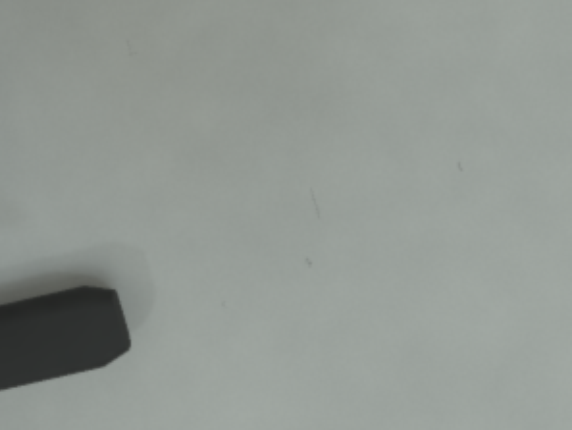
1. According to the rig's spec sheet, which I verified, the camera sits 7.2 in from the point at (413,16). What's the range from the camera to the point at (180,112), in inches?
7.4 in
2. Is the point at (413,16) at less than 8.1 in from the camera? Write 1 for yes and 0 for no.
1
